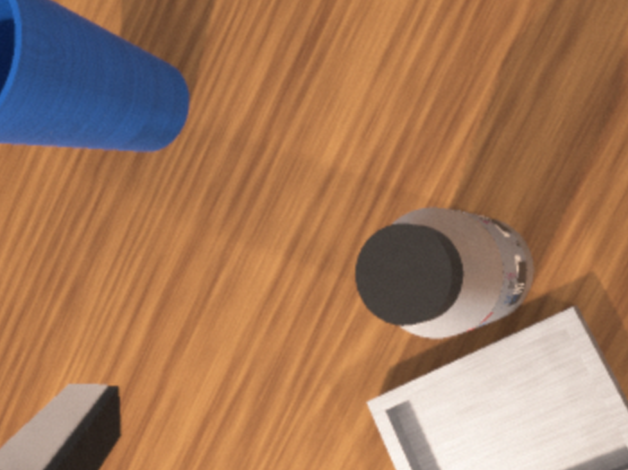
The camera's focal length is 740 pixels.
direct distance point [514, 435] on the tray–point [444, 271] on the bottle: 0.115 m.
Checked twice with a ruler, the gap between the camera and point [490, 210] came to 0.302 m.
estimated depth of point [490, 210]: 0.302 m.
